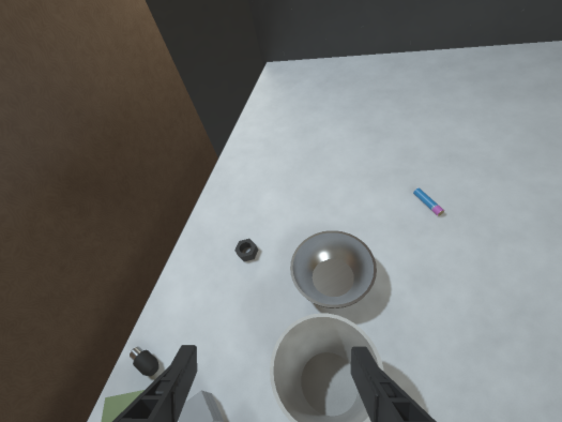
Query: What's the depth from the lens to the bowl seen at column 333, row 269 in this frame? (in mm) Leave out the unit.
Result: 351
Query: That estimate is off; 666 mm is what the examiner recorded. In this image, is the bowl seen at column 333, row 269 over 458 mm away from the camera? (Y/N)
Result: Y
